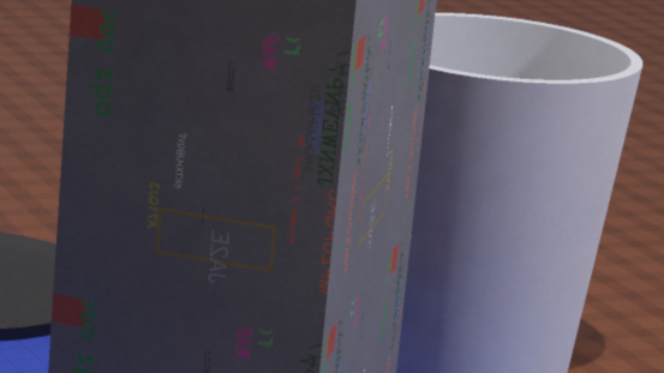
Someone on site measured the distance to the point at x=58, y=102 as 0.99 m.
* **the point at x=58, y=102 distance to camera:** 0.99 m
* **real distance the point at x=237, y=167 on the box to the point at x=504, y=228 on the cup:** 0.13 m
